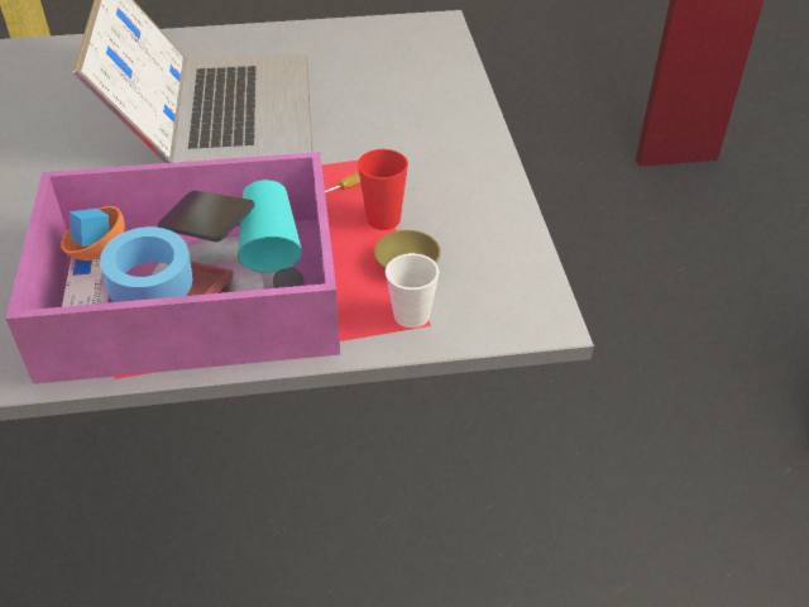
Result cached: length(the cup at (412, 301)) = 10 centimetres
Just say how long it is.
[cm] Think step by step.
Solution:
Actual span = 10.0 cm (from the question)
Answer: 10.0 cm
